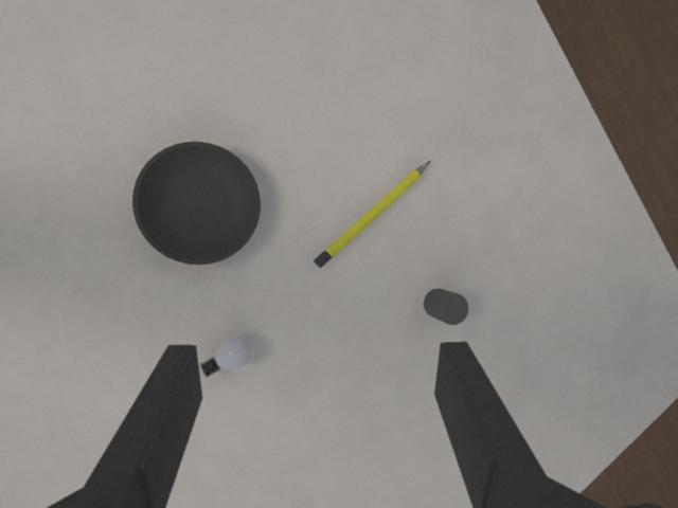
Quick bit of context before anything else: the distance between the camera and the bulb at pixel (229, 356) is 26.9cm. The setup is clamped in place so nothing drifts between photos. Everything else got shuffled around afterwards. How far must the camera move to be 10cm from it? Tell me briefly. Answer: That comes to 16.9cm.
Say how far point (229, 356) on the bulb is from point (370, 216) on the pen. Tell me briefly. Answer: It comes to 12.1cm.
